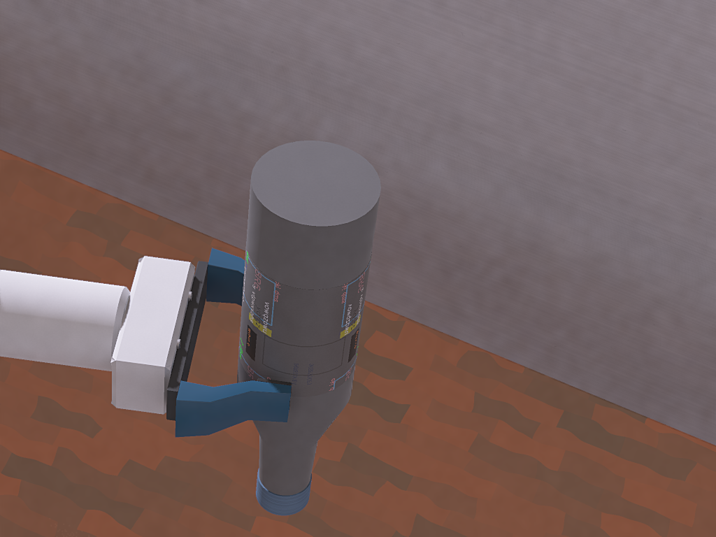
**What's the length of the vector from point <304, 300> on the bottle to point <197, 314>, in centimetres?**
9 centimeters

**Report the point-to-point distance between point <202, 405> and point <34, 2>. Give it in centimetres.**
61.3 centimeters

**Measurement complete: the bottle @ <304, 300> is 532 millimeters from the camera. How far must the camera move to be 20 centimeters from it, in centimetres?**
33.2 centimeters

